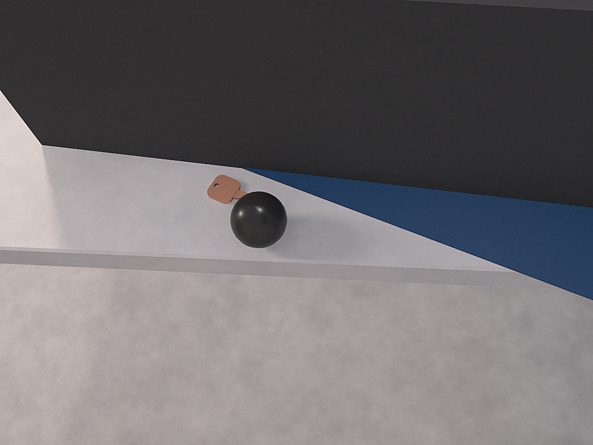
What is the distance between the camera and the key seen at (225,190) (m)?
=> 0.471
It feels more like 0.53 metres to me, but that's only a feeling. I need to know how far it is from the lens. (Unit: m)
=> 0.471
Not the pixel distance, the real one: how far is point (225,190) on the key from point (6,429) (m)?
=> 0.851
